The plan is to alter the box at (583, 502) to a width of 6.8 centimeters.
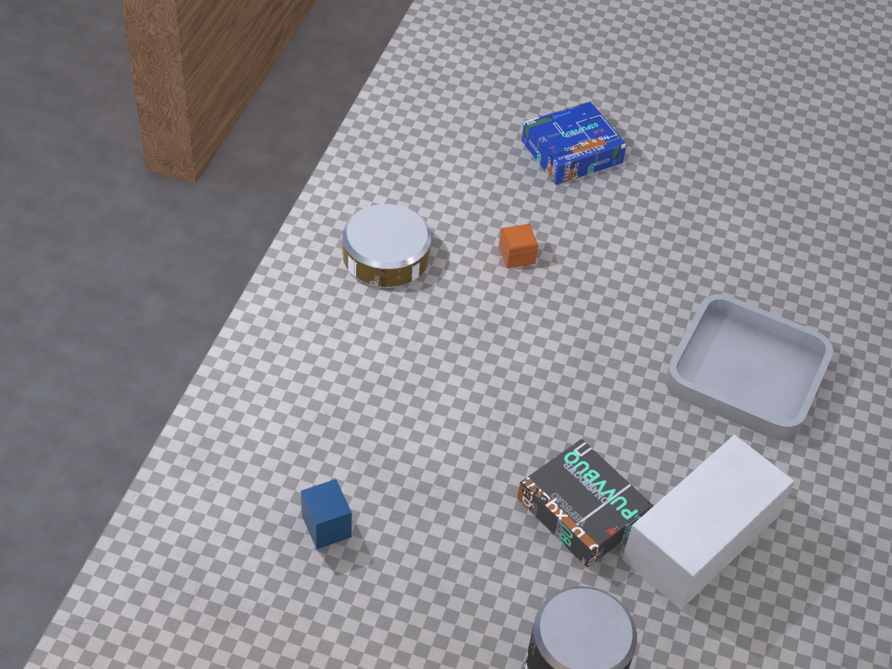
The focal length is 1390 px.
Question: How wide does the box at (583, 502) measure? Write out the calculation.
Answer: Distance ≈ 116.0 cm
Edges: (546, 463), (623, 539)
Size in the image = √((623 − 546)² + (539 − 463)²) = 108 px
Physical size = distance × size in the image ÷ focal length = 116.0 × 108 ÷ 1390 = 9.0 cm
